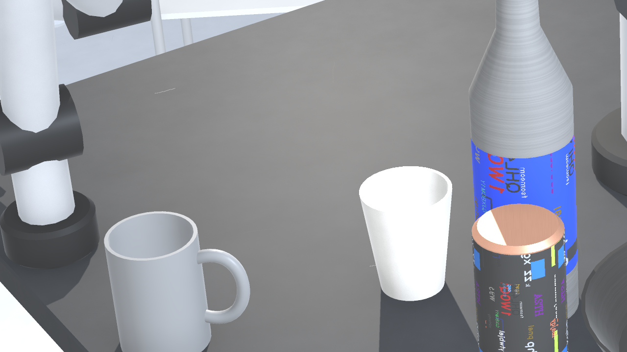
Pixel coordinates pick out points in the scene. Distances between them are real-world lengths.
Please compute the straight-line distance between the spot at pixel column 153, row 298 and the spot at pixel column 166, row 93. 1.5 ft
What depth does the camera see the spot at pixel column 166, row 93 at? 6.5 ft
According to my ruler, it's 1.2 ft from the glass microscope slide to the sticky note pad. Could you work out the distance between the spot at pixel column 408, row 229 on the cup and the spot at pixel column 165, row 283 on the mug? 0.6 ft
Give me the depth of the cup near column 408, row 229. 5.2 ft
